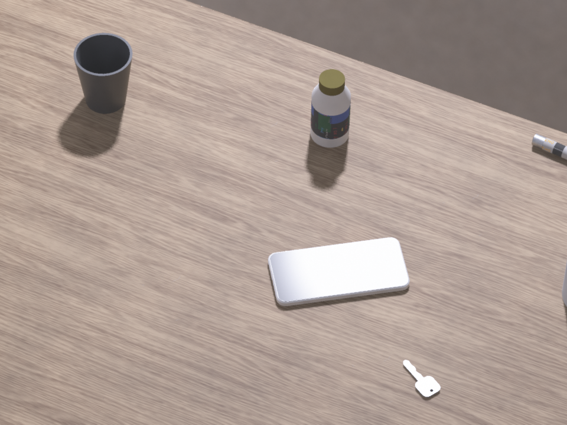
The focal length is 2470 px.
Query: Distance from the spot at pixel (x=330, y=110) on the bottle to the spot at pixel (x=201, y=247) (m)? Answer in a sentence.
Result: I get 0.22 meters.
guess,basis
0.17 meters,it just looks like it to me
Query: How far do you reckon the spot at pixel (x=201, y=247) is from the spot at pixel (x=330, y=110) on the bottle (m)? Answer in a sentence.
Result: I get 0.22 meters.
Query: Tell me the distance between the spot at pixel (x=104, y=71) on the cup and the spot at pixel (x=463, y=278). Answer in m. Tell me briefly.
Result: Around 0.51 meters.
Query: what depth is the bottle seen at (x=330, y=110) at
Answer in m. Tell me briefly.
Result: 2.84 meters, roughly.
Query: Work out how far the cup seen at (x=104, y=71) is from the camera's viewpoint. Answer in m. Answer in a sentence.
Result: The depth is 2.93 meters.
